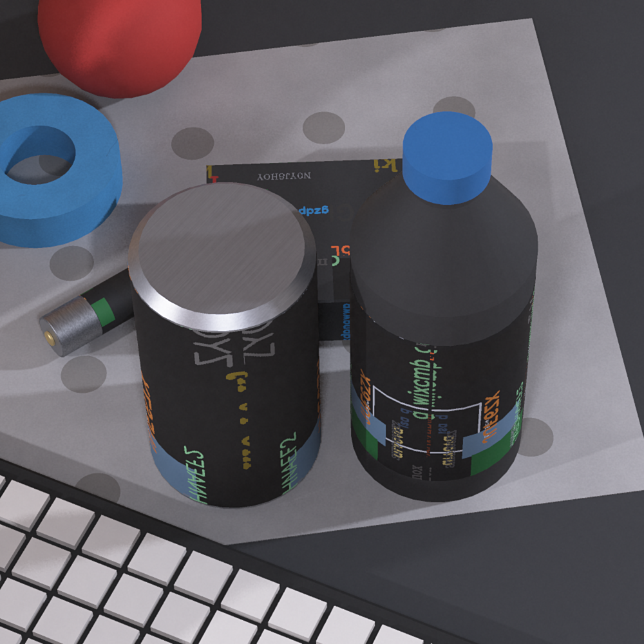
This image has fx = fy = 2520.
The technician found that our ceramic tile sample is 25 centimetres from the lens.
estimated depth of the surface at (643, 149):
106 centimetres
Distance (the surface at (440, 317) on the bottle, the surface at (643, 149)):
23 centimetres
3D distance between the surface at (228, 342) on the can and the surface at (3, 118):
23 centimetres
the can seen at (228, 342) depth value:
87 centimetres
